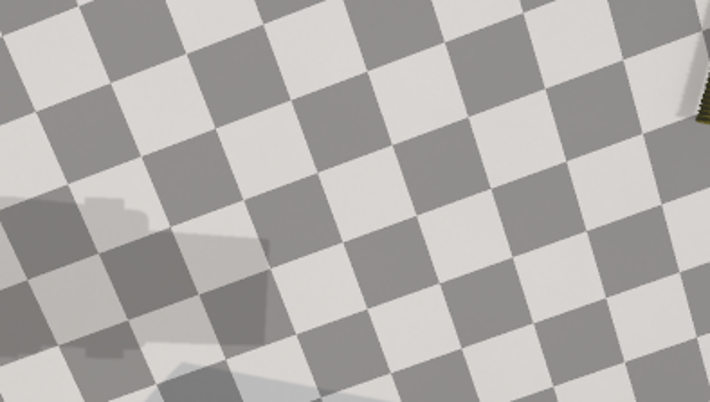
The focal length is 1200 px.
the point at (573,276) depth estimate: 194 mm
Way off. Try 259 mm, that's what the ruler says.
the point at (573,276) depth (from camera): 259 mm
